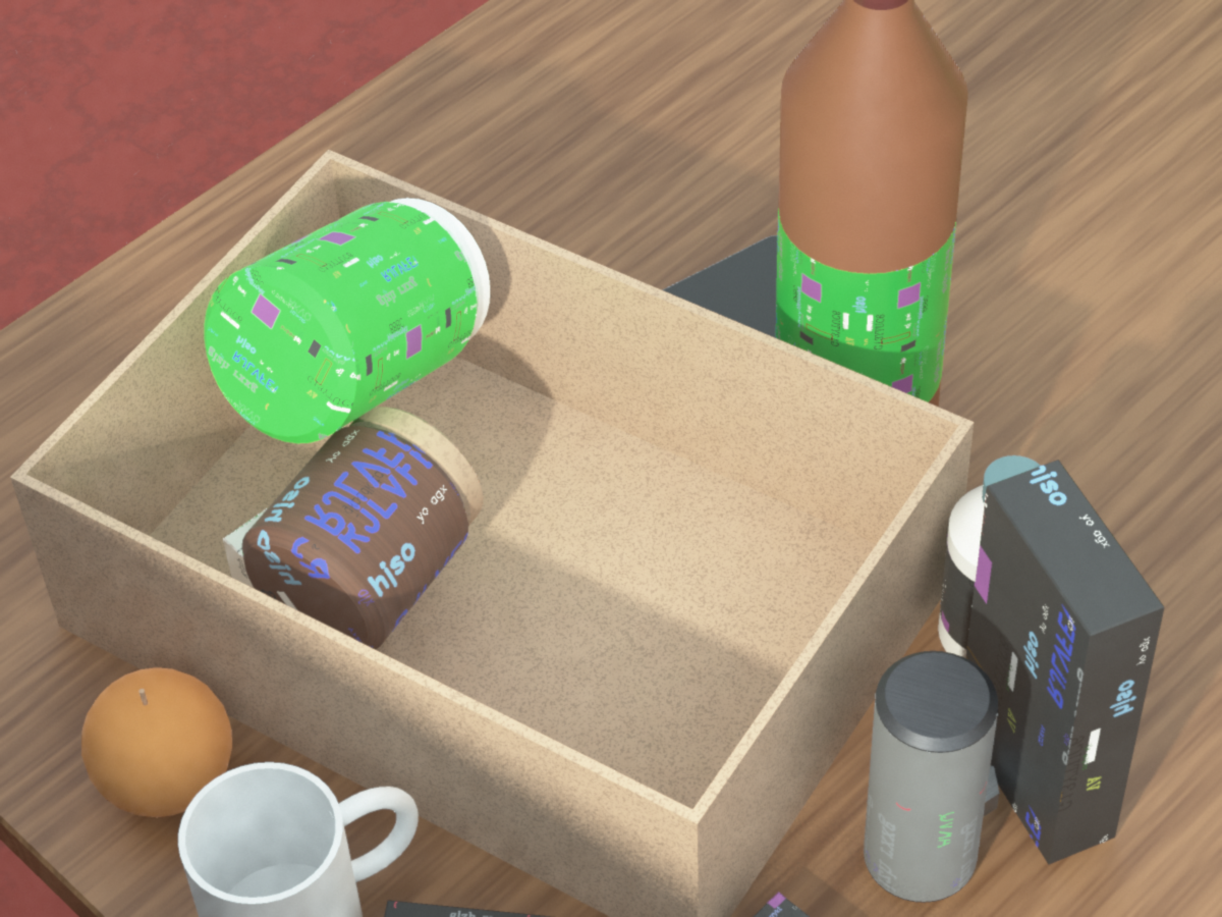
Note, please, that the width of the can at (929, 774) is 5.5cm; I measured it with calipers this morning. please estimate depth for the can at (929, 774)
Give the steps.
Real size ≈ 5.5 cm (given)
Opposite edges: (870, 772), (987, 781)
Size in the image = √((987 - 870)² + (781 - 772)²) = 117 px
Focal length ≈ 2620 px
Distance = focal length · real size / size in the image = 2620 · 5.5 / 117 = 123.2 cm
